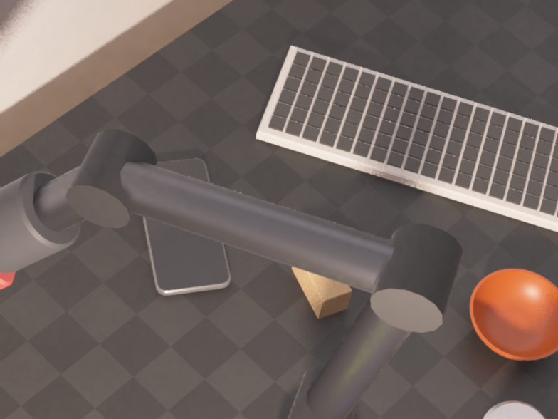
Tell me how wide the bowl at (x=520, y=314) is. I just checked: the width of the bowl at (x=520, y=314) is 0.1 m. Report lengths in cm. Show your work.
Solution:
Real span ≈ 10.0 cm, as given
So the width is 10.0 cm.
